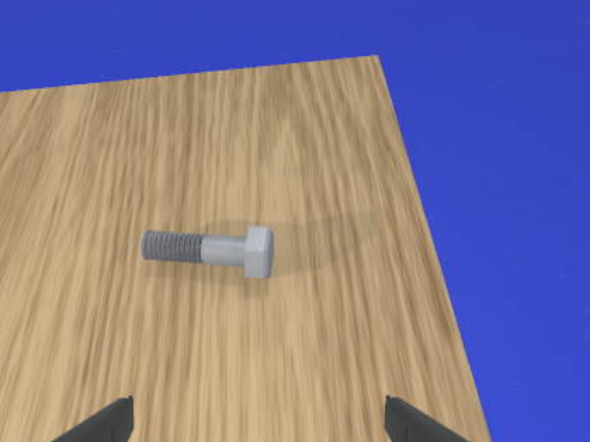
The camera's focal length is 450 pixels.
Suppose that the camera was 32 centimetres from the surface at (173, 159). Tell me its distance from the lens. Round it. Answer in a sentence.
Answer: The depth of the surface at (173, 159) is 32 centimetres.
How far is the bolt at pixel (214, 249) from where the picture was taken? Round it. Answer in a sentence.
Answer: The camera is separated from the bolt at pixel (214, 249) by 25 centimetres.
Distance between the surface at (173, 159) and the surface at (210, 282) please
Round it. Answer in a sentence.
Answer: The vector from the surface at (173, 159) to the surface at (210, 282) has a length of 11 centimetres.
